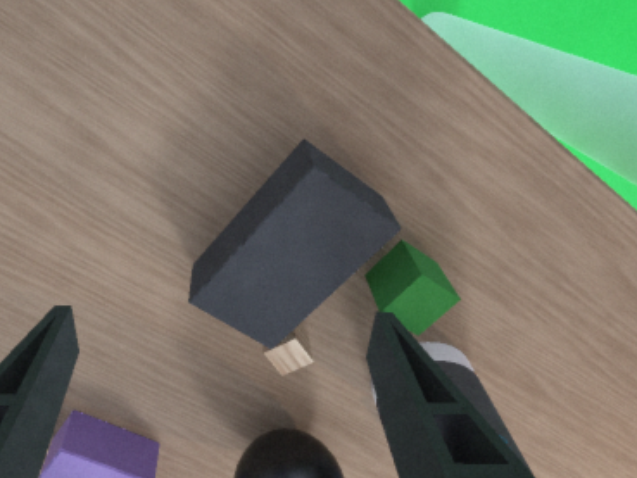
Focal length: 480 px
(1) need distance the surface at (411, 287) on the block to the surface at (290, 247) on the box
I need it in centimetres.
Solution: 6.7 cm
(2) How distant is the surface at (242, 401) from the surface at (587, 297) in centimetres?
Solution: 22.3 cm
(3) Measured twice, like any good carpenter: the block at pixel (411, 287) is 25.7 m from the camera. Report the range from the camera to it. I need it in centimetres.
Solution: It looks closer to 25.7 cm, so I'd double-check that 25.7 m.
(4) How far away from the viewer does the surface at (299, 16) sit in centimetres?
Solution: 20.2 cm
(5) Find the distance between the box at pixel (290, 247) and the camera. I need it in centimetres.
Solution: 23 cm
